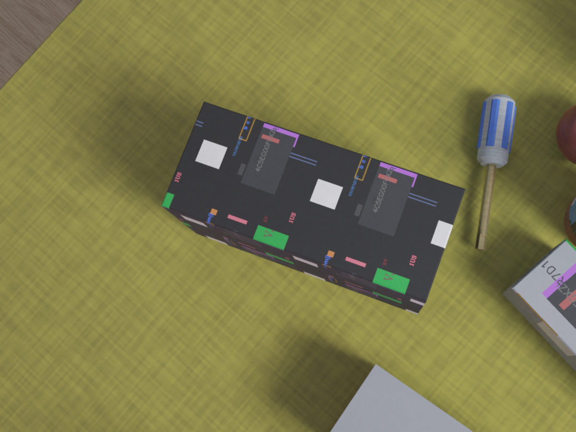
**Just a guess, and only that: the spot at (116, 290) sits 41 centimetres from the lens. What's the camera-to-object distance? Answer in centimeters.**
54.6

